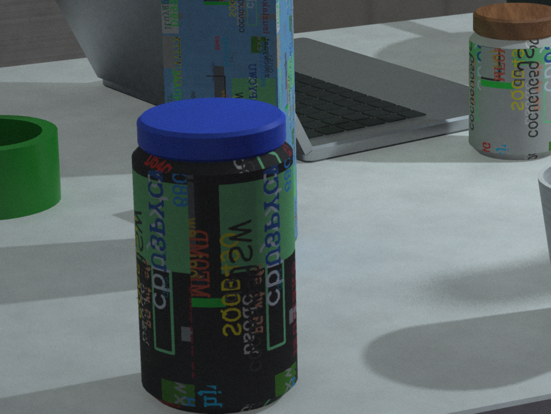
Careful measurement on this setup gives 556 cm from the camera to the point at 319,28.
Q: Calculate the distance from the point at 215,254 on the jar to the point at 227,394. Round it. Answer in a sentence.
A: Taking depth into account, the point at 215,254 on the jar and the point at 227,394 are 8 cm apart.
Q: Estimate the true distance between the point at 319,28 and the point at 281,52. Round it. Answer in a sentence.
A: A string stretched from the point at 319,28 to the point at 281,52 would measure 417 cm.
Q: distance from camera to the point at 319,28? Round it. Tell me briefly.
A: The depth of the point at 319,28 is 556 cm.
